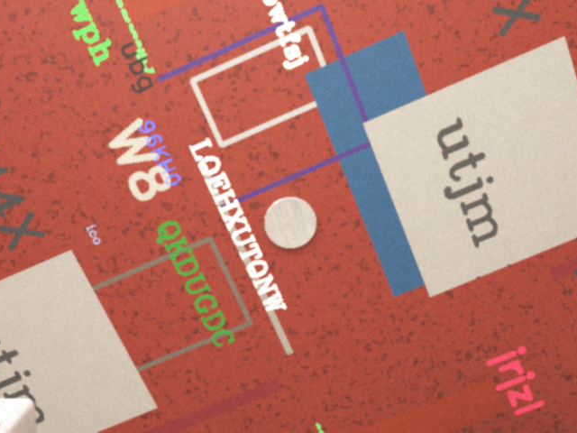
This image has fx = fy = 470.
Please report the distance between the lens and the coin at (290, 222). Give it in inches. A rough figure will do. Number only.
7
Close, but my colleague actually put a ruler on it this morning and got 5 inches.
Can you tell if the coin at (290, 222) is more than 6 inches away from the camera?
no
